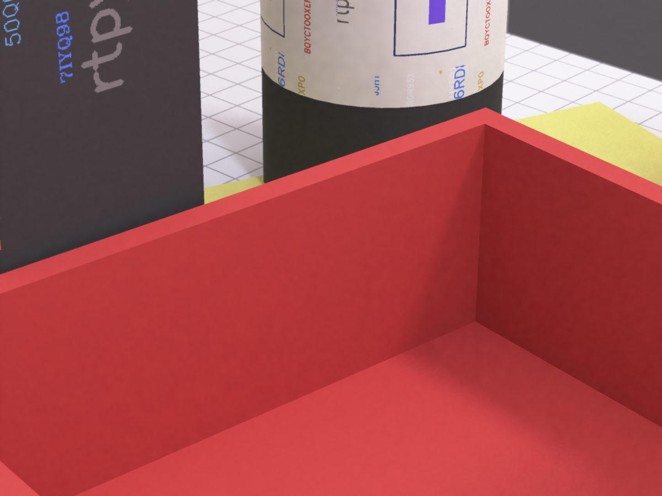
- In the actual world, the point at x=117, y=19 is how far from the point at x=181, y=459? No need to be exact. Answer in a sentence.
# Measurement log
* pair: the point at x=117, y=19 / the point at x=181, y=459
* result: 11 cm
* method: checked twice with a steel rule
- The vector from the point at x=117, y=19 to the point at x=181, y=459 has a length of 11 cm.
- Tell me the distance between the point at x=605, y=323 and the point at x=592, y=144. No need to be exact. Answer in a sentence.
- Measured in 3D, the distance from the point at x=605, y=323 to the point at x=592, y=144 is 16 cm.
